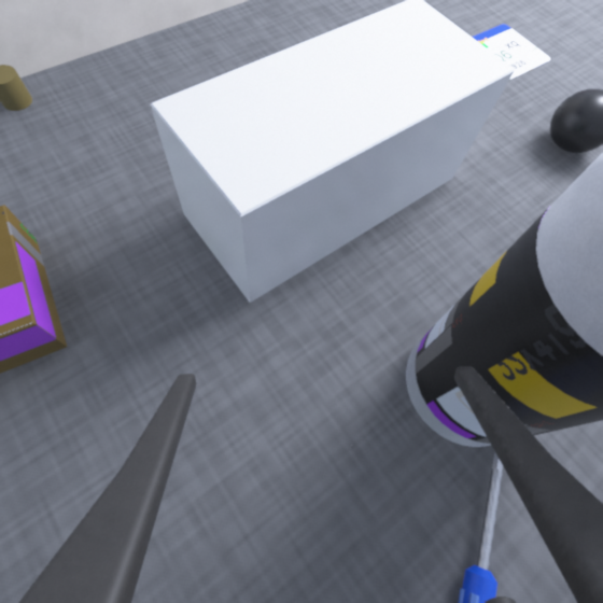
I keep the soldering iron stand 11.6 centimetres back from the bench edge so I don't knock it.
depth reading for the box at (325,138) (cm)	17.3
